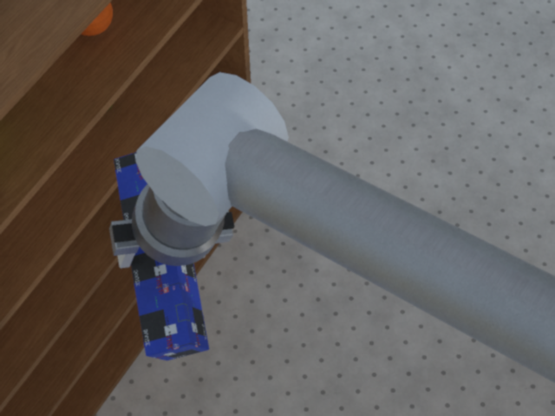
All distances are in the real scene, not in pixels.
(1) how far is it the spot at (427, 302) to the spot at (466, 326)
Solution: around 2.6cm
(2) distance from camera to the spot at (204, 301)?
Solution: around 183.3cm
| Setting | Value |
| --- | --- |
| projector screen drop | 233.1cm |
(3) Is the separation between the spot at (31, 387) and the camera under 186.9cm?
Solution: yes
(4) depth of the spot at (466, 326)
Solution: around 60.2cm
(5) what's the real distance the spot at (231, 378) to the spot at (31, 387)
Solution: around 34.8cm
